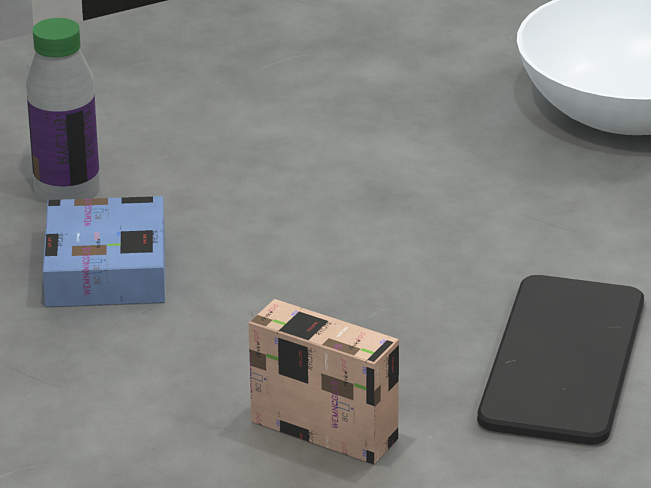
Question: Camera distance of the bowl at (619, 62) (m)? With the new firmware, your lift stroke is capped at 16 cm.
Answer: 1.89

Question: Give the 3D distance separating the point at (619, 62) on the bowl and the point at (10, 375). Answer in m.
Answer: 0.54

